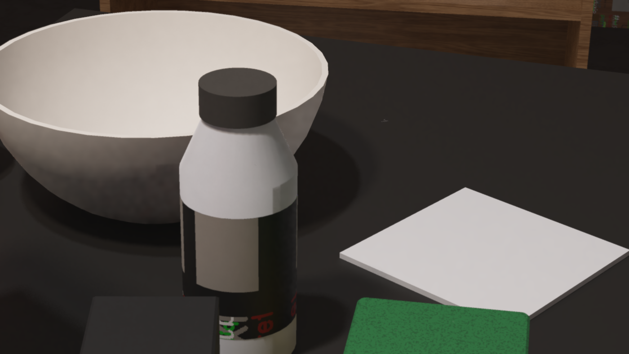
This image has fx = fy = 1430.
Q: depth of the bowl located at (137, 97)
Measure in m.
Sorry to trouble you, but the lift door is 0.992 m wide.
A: approximately 0.767 m
